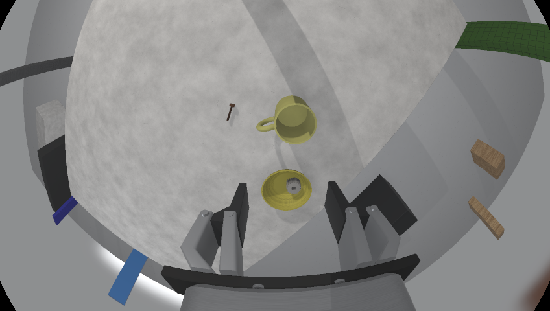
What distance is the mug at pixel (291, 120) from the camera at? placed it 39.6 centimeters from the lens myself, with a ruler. 39.6 centimeters
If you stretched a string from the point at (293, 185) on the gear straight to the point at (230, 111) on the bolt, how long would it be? Roughly 22.1 centimeters
